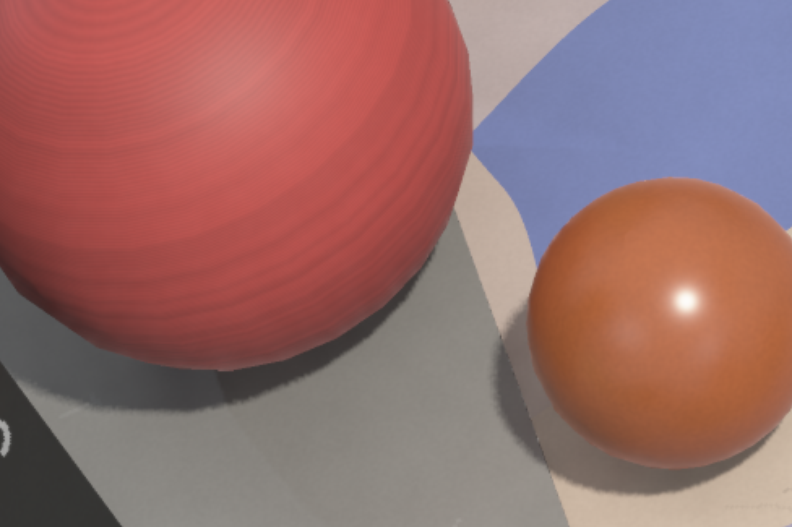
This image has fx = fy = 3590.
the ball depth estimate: 47.1 cm
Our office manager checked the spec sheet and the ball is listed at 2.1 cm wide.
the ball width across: 2.1 cm
